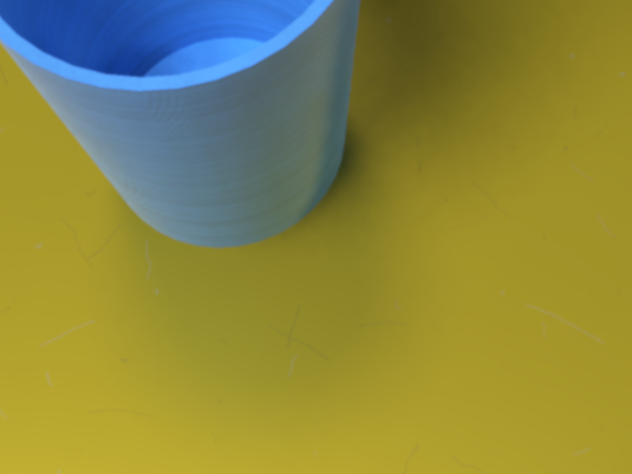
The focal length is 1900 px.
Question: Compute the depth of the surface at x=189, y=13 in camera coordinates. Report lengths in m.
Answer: ~0.489 metres

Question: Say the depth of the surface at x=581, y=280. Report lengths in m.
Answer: ~0.468 metres

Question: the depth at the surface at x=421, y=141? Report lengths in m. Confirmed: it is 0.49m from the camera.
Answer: 0.49 metres

